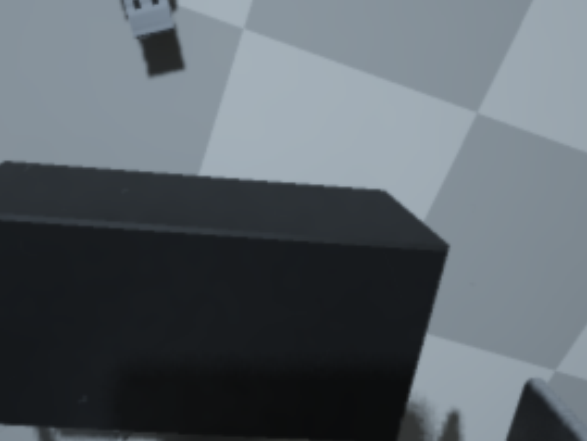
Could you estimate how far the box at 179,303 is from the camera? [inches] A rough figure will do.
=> I'd estimate 3 inches.
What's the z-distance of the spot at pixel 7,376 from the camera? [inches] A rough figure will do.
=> It's about 3 inches away.
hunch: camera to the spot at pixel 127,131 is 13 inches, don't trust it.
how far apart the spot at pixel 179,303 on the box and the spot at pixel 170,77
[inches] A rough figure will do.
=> Just about 2 inches.
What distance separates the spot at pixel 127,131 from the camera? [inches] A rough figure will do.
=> It's 4 inches away.
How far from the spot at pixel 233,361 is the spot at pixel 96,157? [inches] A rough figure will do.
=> Around 2 inches.
